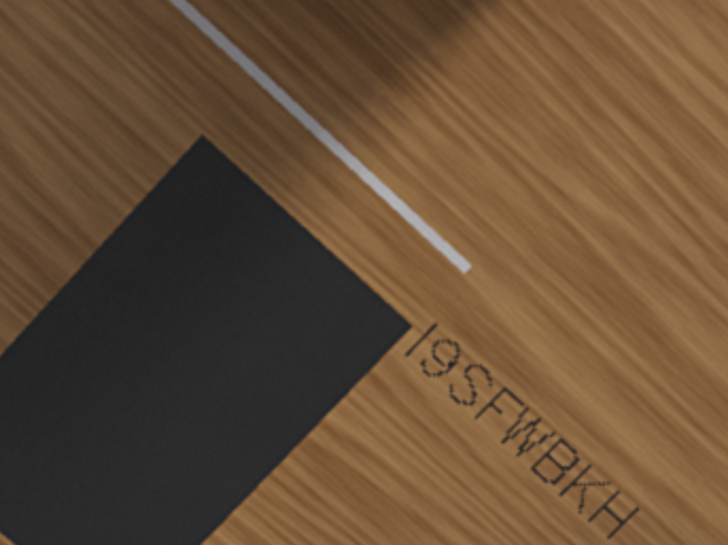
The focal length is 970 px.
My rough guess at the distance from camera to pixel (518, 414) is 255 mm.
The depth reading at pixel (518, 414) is 215 mm.
